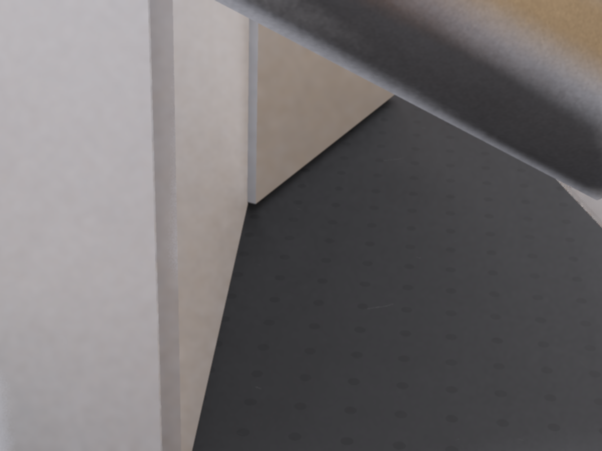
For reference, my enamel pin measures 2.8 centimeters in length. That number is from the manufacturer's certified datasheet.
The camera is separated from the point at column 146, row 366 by 49 centimeters.
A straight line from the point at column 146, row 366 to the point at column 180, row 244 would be 5.2 centimeters long.
